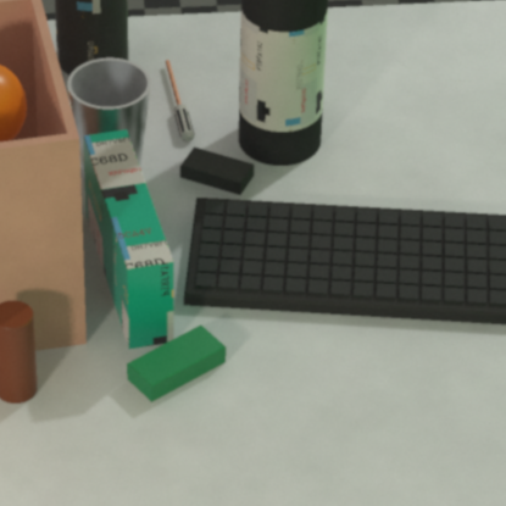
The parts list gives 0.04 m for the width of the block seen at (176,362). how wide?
0.04 m

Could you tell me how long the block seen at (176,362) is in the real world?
0.09 m

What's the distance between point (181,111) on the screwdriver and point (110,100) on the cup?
0.1 m

